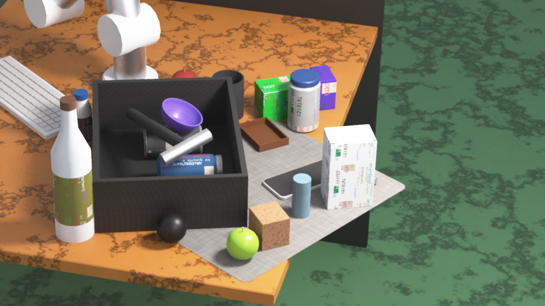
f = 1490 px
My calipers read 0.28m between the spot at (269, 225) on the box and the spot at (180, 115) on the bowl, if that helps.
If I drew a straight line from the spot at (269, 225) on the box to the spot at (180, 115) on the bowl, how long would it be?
0.28m.
